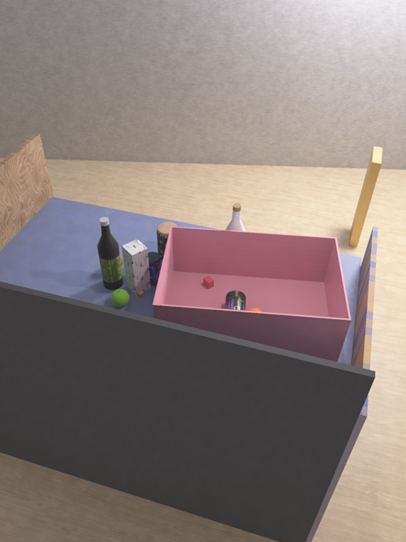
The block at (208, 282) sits 6.1 ft from the camera.
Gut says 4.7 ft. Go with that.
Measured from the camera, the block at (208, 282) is 6.1 ft away.
